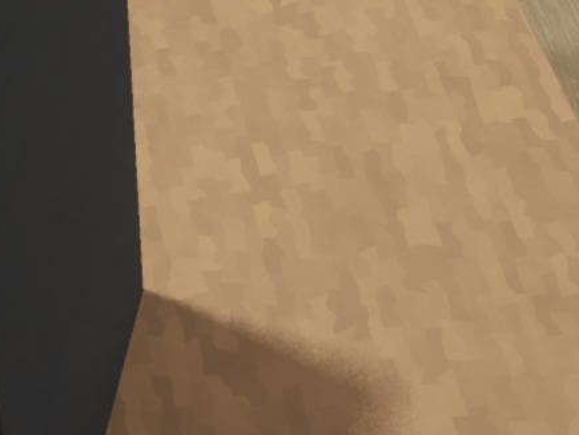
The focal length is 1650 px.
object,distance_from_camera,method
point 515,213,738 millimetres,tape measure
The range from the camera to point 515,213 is 738 millimetres.
